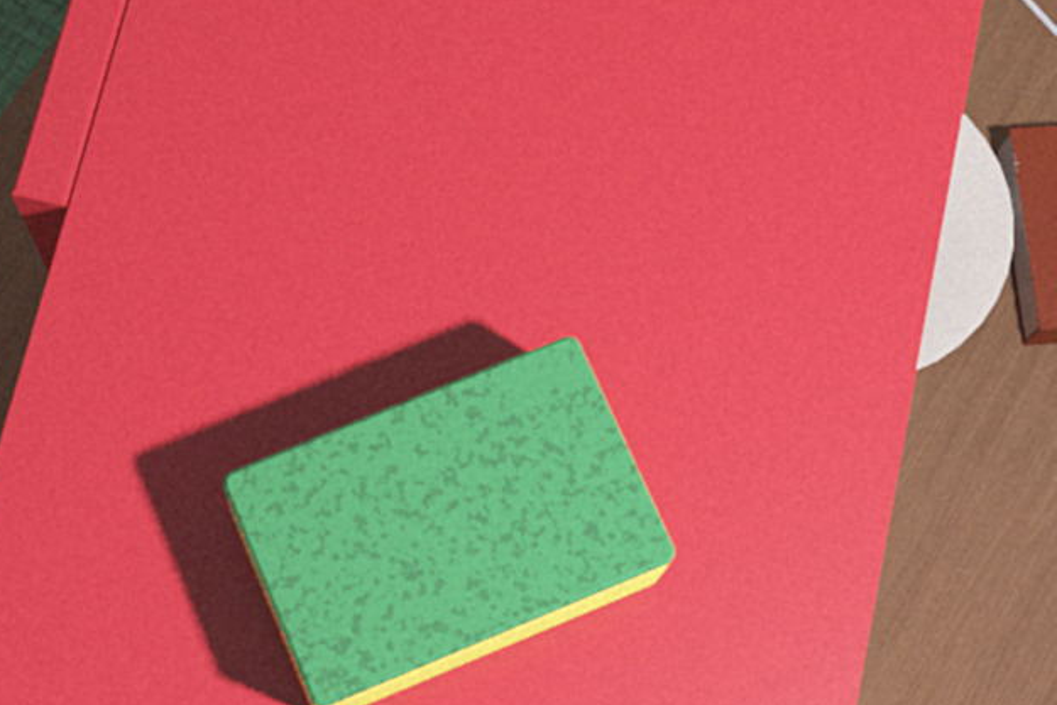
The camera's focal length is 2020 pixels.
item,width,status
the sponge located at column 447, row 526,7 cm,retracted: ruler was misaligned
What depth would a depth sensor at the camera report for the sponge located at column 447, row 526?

45 cm

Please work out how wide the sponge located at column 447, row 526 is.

6 cm

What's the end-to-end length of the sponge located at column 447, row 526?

9 cm

